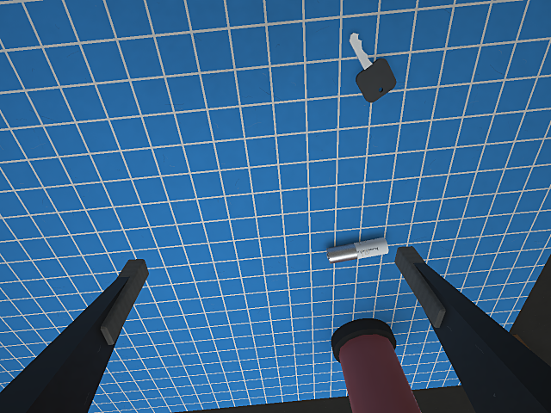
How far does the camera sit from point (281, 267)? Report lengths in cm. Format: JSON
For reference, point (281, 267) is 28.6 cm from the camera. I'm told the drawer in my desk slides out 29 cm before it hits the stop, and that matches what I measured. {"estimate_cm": 28.6}
